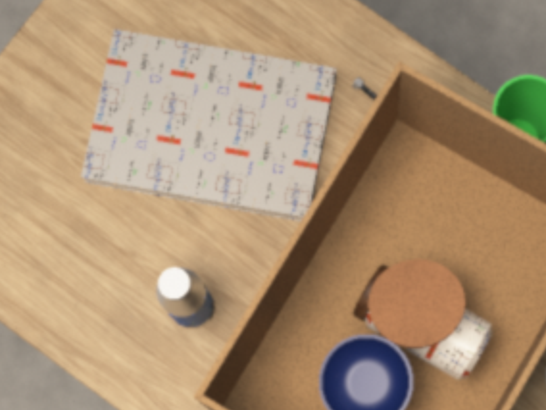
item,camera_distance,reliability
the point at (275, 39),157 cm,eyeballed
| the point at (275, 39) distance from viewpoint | 155 cm |
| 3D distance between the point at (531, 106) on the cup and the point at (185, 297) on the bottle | 42 cm |
